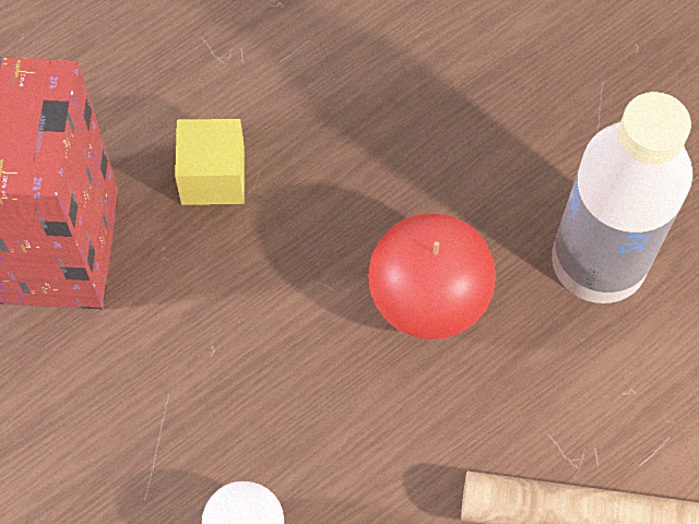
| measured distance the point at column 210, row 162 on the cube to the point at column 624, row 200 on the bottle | 224 millimetres |
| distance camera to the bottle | 657 millimetres |
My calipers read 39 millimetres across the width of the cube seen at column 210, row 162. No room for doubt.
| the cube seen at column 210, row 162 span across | 39 millimetres |
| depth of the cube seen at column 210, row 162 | 815 millimetres |
